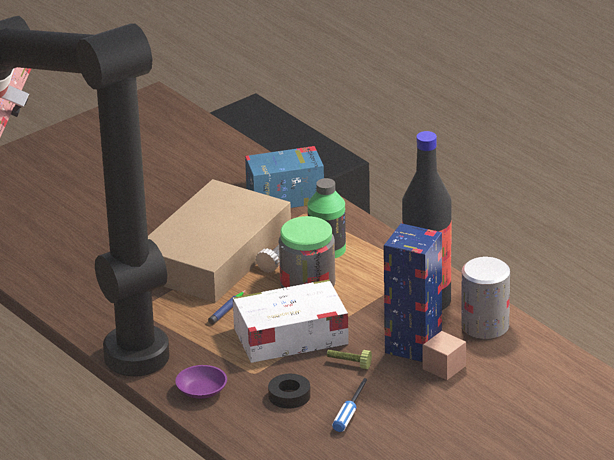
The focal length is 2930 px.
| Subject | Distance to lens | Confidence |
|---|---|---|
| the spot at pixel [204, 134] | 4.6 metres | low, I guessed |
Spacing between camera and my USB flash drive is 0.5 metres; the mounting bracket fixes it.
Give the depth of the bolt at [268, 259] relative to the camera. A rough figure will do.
~4.7 metres
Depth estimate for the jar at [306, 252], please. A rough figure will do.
~4.6 metres
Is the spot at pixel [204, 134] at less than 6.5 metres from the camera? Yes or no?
yes
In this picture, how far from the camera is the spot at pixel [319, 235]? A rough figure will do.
~4.6 metres
